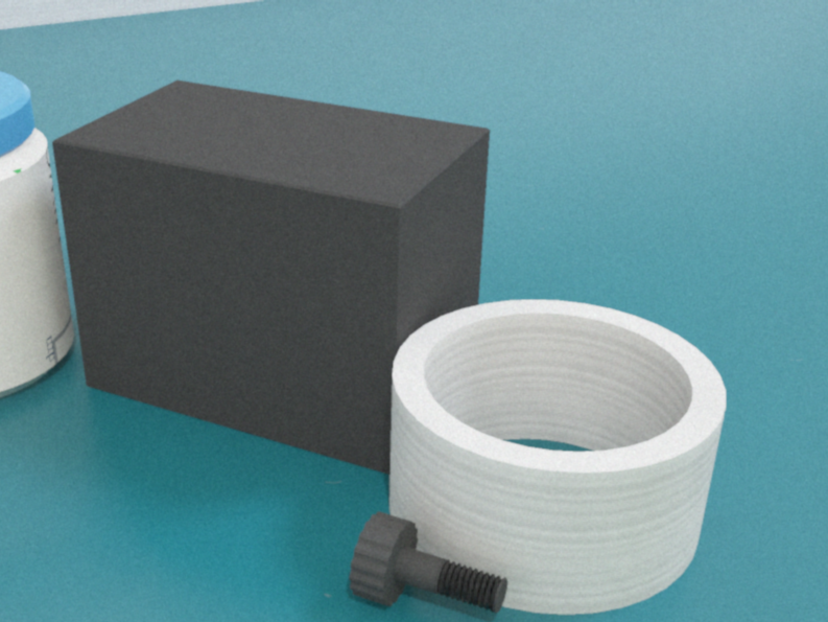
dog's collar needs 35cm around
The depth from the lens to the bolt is 30.9cm.
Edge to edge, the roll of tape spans 8.8cm.
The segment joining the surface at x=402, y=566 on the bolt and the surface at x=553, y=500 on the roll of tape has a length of 4.5cm.
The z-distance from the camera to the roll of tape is 29.4cm.
